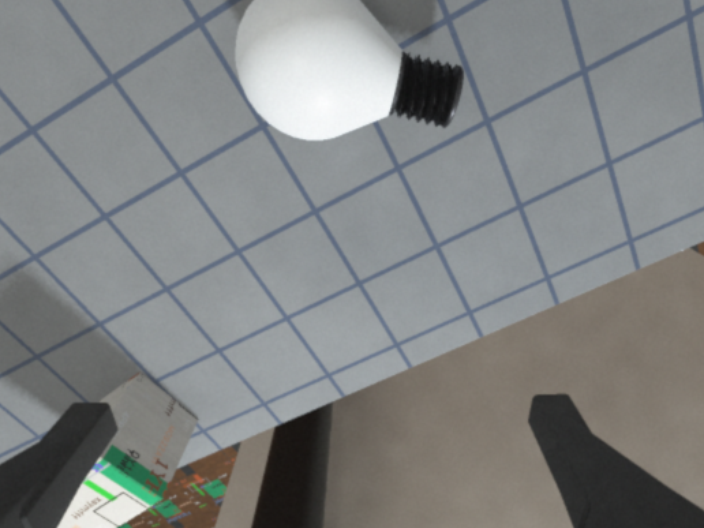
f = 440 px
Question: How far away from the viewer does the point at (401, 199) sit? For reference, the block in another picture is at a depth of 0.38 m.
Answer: ~0.232 m.

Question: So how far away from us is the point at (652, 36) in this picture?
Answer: ~0.197 m.

